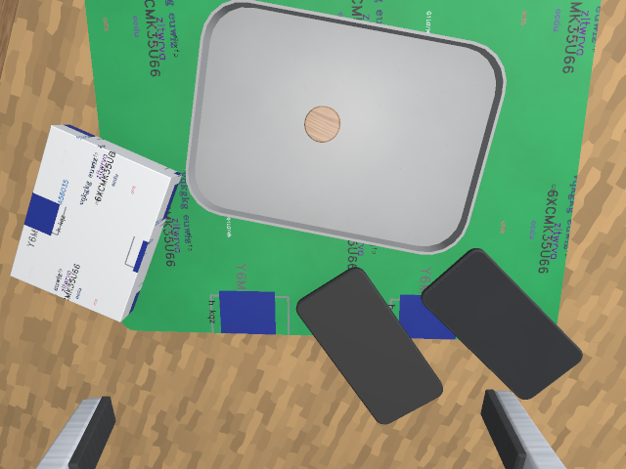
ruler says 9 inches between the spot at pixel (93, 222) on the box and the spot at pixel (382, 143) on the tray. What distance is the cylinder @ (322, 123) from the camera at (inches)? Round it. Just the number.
13
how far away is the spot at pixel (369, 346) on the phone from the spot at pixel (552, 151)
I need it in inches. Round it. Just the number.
8
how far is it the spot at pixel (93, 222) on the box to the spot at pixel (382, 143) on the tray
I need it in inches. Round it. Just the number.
9
